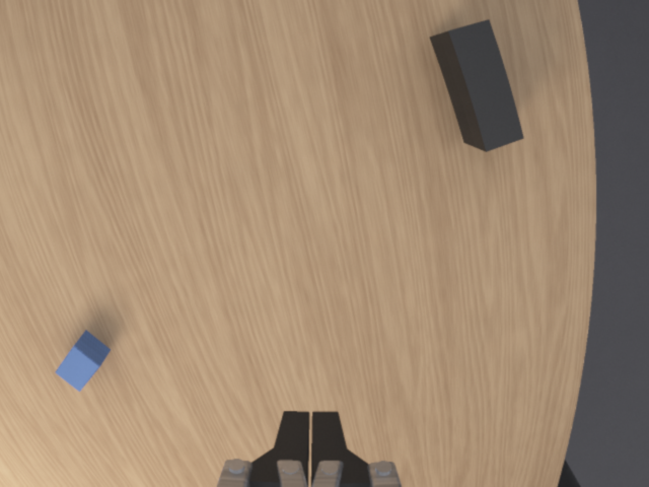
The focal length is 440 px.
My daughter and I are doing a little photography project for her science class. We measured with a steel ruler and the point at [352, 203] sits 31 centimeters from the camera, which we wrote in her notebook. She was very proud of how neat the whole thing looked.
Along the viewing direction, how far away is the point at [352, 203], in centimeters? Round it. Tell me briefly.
The stated value is 31 centimeters.
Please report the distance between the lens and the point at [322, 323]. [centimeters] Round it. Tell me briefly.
Depth: 34 centimeters.
